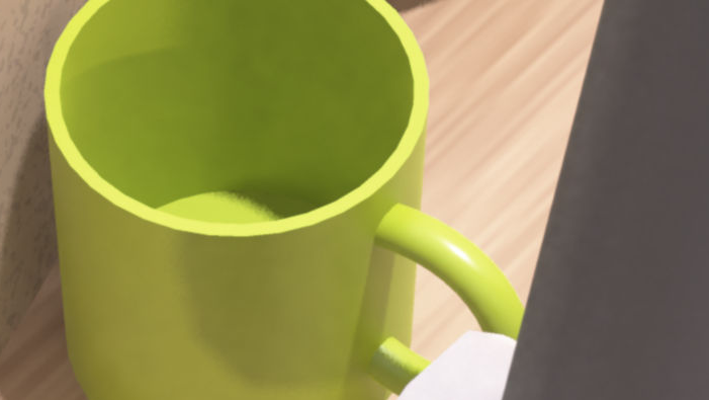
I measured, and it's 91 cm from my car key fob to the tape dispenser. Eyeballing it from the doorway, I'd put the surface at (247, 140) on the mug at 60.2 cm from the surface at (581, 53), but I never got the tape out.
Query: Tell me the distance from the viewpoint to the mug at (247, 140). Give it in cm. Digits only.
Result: 65.2
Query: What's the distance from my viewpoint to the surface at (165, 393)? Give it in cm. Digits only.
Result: 60.4
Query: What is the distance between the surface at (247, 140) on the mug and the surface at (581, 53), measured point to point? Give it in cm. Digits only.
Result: 9.8
